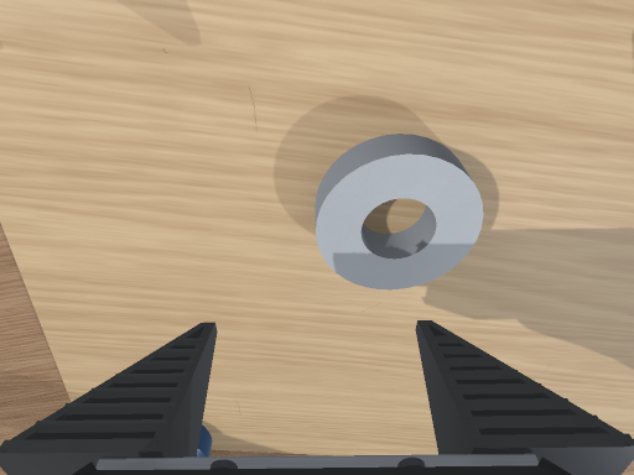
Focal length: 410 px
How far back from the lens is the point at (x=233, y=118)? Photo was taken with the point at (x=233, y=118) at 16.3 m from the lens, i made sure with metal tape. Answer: It looks closer to 16.3 cm, so I'd double-check that 16.3 m.
